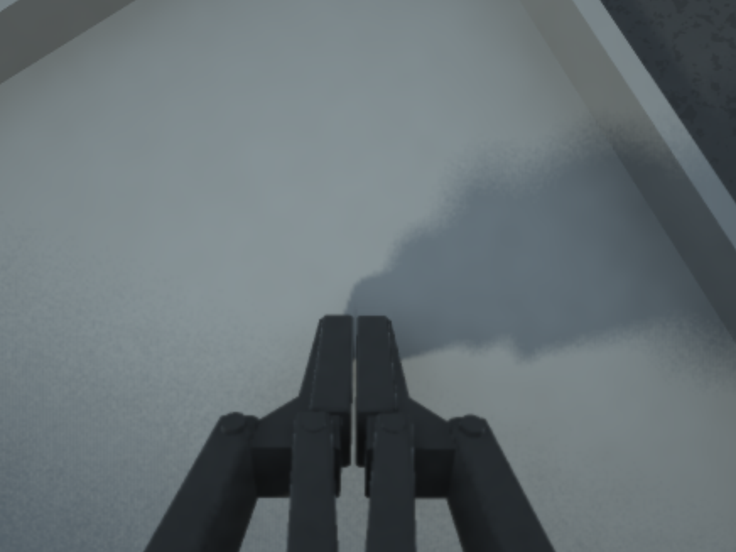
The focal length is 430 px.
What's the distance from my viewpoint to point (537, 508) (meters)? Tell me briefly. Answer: Roughly 0.114 m from the viewpoint.
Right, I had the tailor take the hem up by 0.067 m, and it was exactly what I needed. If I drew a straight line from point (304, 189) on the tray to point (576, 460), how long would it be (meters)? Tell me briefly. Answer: 0.111 m or so.
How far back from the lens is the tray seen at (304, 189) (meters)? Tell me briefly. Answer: 0.136 m, roughly.
